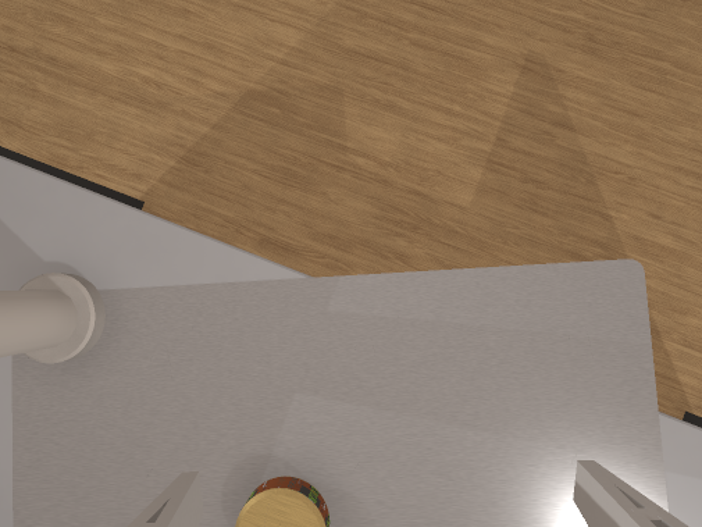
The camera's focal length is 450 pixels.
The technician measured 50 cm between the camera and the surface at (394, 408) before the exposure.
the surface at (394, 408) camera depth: 50 cm
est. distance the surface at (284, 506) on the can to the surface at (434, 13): 134 cm
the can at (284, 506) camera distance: 46.1 cm
